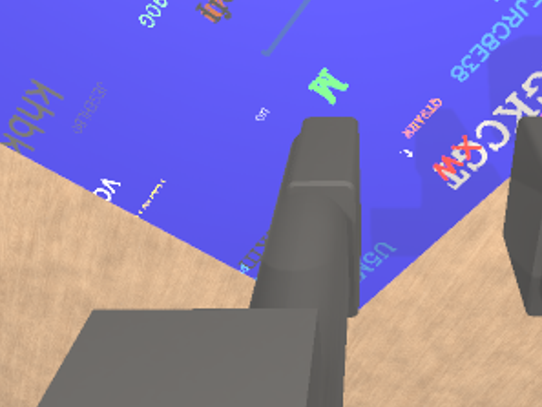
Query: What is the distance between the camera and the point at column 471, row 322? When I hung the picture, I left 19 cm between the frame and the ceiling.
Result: 114.7 cm
